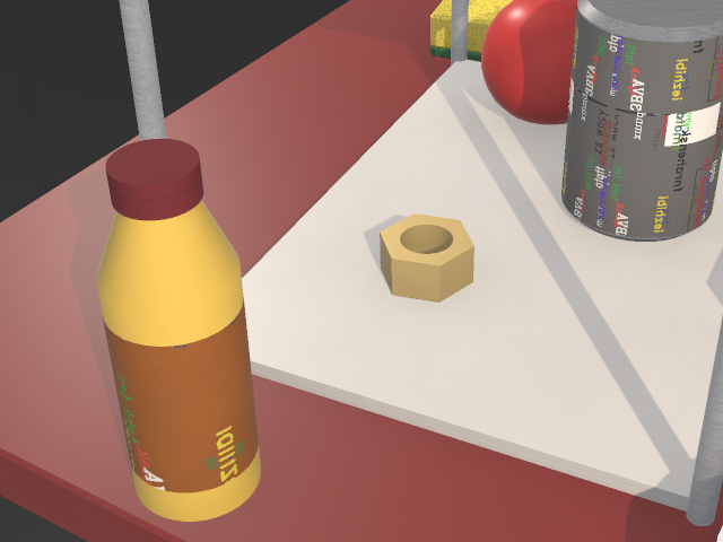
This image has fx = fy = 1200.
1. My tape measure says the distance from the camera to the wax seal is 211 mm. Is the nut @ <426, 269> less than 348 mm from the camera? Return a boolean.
False
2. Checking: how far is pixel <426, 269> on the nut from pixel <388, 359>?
Straight-line distance, pixel <426, 269> on the nut to pixel <388, 359>: 48 mm.
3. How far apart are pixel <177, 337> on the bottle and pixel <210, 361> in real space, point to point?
Going straight from pixel <177, 337> on the bottle to pixel <210, 361> covers 17 mm.
